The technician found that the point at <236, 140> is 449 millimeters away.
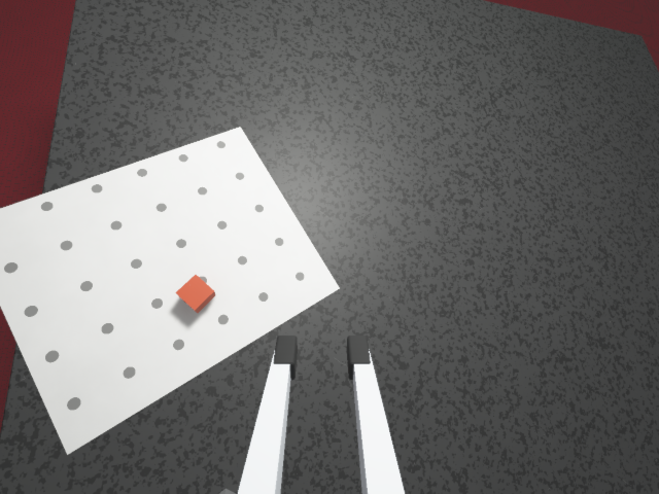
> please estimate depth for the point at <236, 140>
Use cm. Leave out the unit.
44.9
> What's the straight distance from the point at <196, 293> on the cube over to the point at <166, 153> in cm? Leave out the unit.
18.9
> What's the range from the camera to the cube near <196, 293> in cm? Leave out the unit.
35.1
